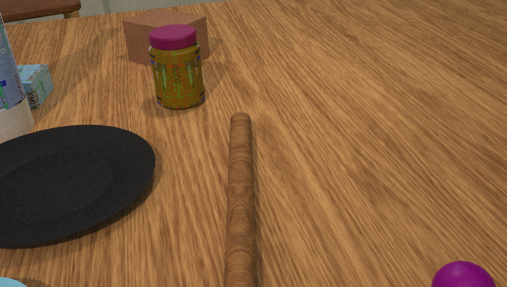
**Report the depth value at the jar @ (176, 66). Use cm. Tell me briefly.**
The camera is 62.2 cm from the jar @ (176, 66).

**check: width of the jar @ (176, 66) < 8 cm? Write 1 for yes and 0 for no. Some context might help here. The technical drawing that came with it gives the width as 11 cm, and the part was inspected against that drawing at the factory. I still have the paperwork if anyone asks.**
0

